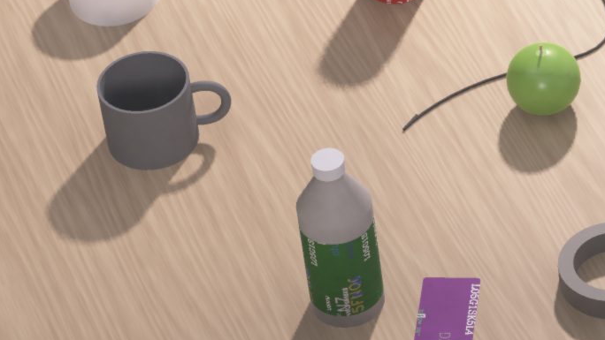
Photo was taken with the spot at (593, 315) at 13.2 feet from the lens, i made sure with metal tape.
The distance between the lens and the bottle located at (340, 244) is 13 feet.
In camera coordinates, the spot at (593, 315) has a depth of 13.2 feet.
